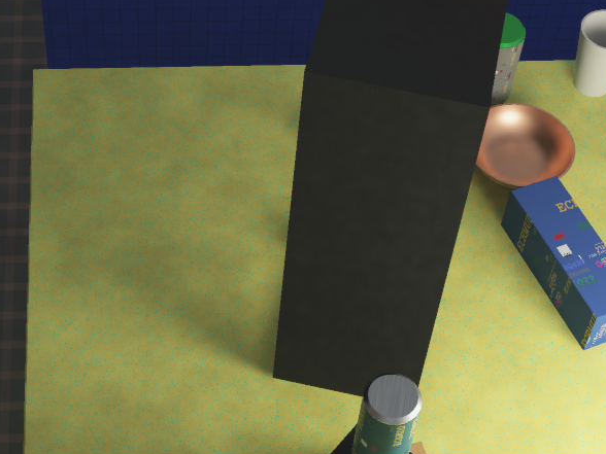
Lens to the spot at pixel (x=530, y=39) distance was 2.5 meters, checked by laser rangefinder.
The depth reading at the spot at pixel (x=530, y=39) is 2.5 meters.
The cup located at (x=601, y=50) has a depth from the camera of 1.9 meters.
